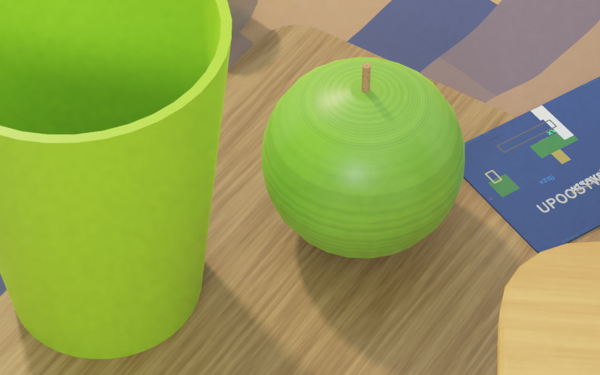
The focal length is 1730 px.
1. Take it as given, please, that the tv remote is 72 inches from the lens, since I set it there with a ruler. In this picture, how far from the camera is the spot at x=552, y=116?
About 23.5 inches
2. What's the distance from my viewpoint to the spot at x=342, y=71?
About 20.9 inches
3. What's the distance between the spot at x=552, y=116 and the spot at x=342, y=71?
About 3.9 inches
